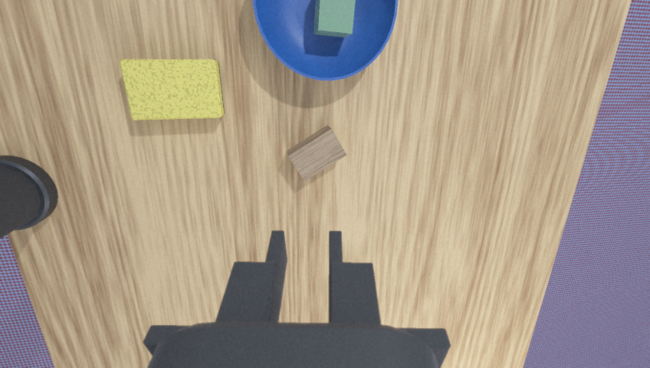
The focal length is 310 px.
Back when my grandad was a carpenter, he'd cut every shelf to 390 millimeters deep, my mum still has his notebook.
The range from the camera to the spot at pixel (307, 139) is 408 millimeters.
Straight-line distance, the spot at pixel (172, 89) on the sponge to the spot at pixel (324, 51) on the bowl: 183 millimeters.
